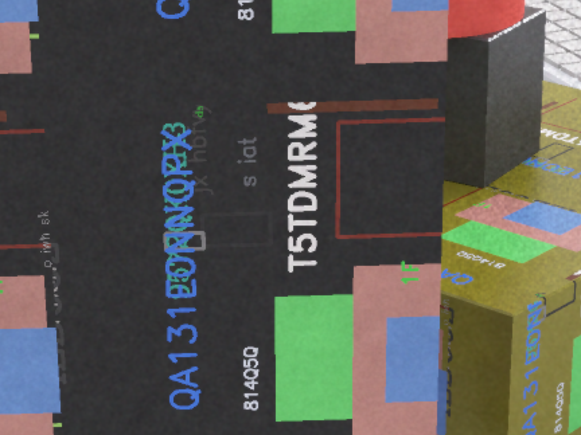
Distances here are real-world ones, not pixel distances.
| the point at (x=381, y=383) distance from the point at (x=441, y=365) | 20.3 cm |
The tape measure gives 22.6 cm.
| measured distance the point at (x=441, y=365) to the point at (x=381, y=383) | 22.6 cm |
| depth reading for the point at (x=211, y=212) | 56.6 cm |
